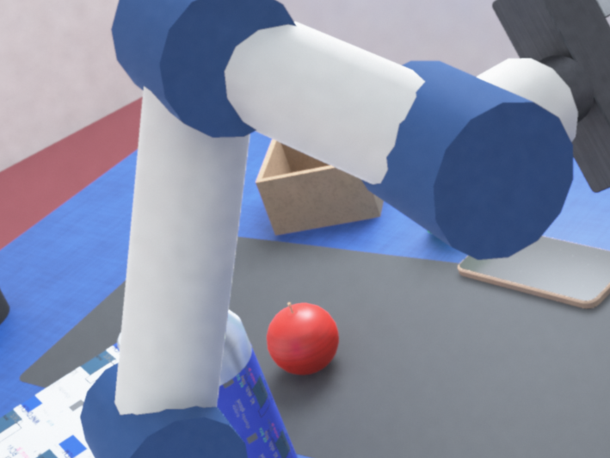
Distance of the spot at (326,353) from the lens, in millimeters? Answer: roughly 1001 mm
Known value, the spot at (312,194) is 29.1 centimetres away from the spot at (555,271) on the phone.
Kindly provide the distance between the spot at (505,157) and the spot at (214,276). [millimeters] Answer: roughly 186 mm
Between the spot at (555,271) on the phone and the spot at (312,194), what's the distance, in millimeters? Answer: 291 mm
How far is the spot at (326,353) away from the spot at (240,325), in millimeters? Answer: roughly 173 mm
